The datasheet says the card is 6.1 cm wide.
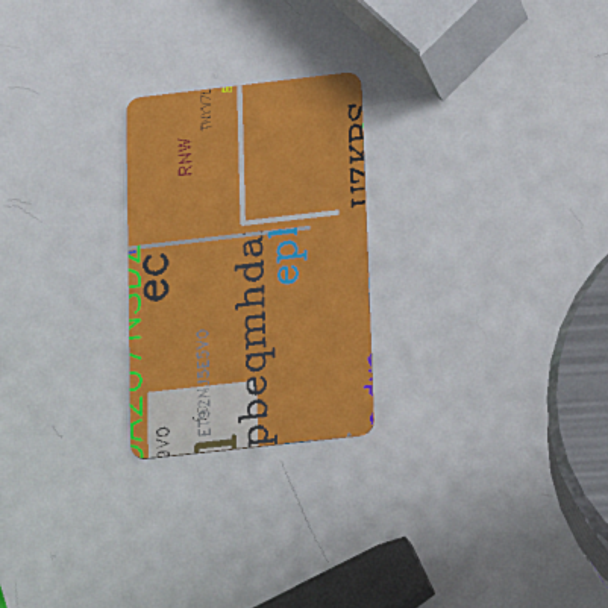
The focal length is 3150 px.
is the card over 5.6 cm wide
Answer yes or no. Yes
